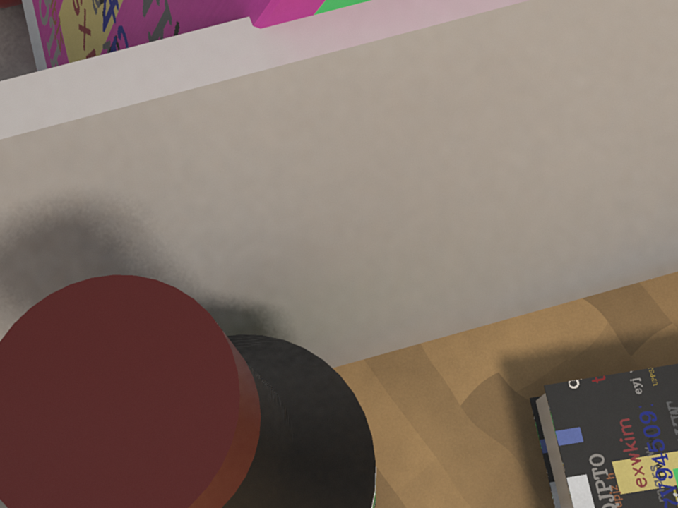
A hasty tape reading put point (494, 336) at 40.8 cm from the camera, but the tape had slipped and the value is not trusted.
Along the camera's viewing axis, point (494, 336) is 32.4 cm out.
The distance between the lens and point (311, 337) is 26.8 cm.
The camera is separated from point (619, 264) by 29 cm.
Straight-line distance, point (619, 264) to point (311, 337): 11.5 cm.
